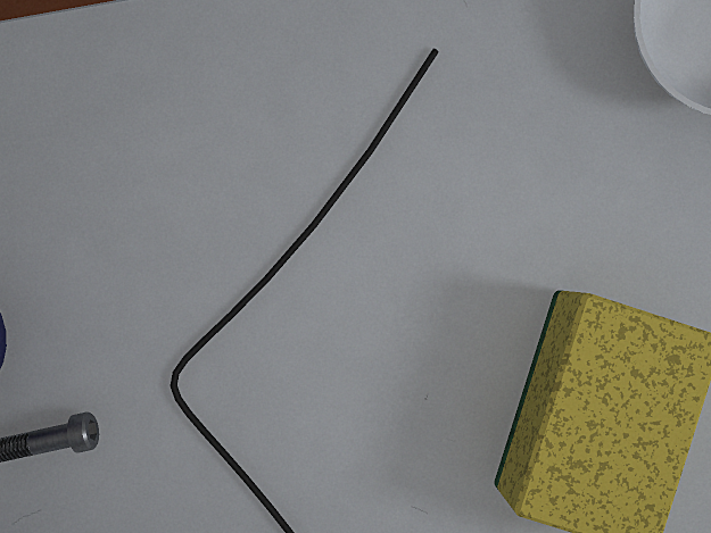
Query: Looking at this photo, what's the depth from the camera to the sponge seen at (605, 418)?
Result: About 0.3 m.
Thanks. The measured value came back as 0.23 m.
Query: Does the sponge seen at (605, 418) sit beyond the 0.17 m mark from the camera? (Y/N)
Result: Y.
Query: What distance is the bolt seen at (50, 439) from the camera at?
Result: About 0.24 m.
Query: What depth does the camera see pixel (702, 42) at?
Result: About 0.26 m.
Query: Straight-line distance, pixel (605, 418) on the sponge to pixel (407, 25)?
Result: About 0.17 m.
